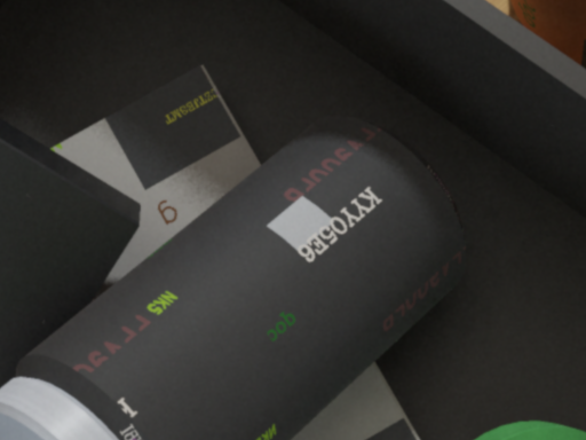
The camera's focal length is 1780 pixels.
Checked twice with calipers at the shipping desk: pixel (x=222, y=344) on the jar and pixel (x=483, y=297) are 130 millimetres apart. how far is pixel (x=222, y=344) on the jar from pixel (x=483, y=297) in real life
I get 130 millimetres.
